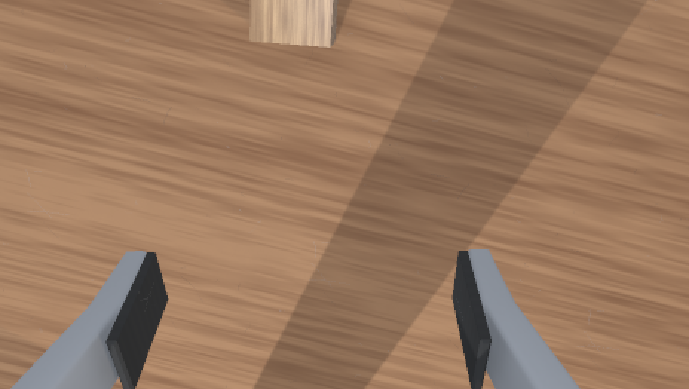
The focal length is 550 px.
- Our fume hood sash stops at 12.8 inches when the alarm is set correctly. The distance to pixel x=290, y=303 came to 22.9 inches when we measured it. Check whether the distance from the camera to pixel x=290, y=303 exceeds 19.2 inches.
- yes
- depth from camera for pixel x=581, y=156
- 20.3 inches
